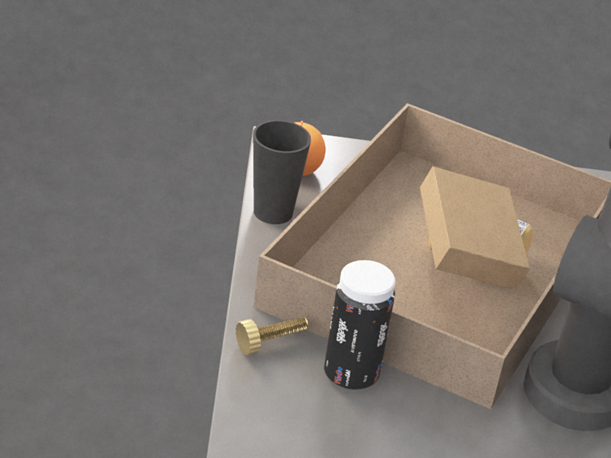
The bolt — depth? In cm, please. 157 cm
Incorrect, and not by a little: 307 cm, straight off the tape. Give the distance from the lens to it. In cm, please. 307 cm
